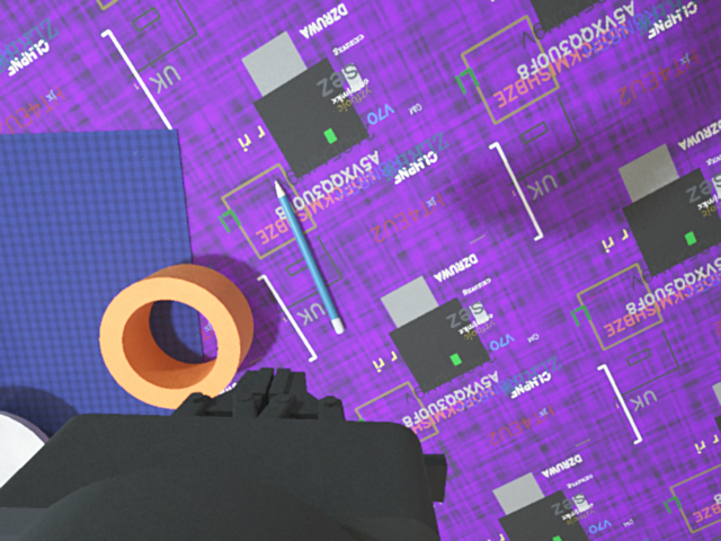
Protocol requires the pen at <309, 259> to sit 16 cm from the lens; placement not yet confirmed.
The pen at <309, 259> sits 39 cm from the camera.
